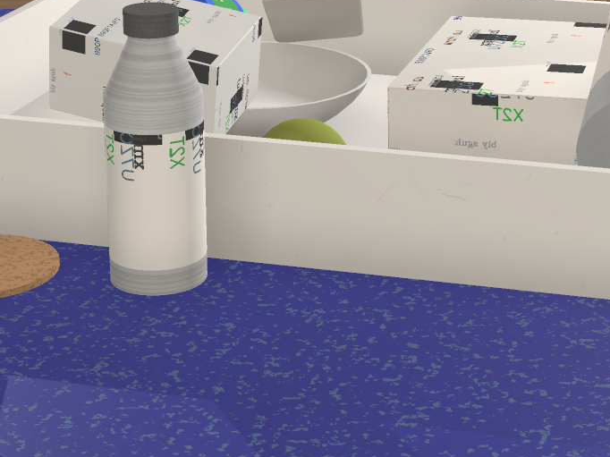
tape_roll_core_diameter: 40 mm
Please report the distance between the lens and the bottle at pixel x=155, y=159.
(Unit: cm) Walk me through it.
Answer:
Real span ≈ 16.3 cm
Edge pixels: (149, 2), (159, 294)
Span in the image = √((159 - 149)² + (294 - 2)²) = 292 px
Focal length ≈ 1660 px
Distance = focal length × real span / span in the image = 1660 × 16.3 / 292 = 92.7 cm
